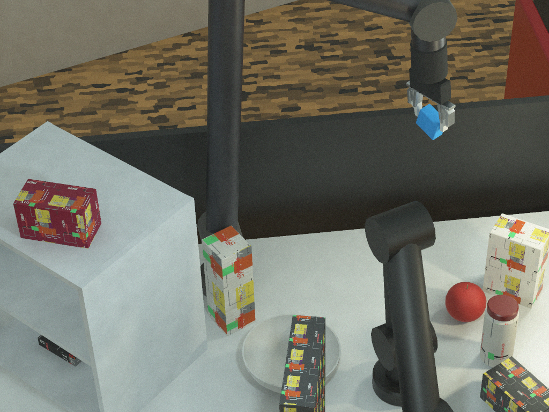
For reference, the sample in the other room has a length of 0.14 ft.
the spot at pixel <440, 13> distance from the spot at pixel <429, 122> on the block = 0.8 ft
